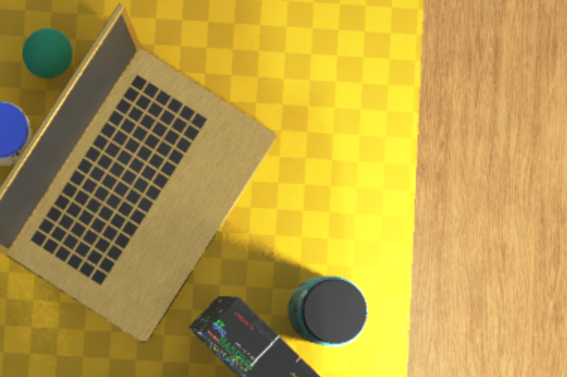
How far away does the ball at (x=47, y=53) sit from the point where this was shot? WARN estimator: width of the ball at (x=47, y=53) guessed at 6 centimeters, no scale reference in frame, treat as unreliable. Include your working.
Actual size ~ 6.4 cm
Opposite edges: (29, 35), (64, 70)
Size in pixels = sqrt((64 - 29)**2 + (70 - 35)**2) = 49 px
Focal length ~ 1540 px
Distance = focal length * actual size / size in pixels = 1540 * 6.4 / 49 = 201.1 cm
